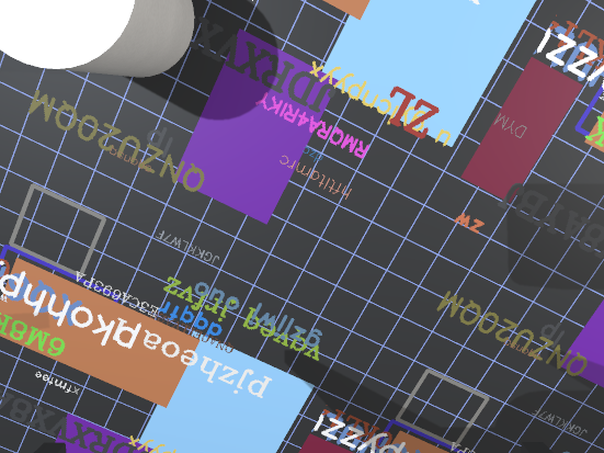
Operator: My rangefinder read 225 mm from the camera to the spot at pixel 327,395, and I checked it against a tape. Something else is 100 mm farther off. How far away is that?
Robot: 325 mm
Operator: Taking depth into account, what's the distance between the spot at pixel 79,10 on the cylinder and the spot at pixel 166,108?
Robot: 72 mm
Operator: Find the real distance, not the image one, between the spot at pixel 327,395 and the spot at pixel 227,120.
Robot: 128 mm
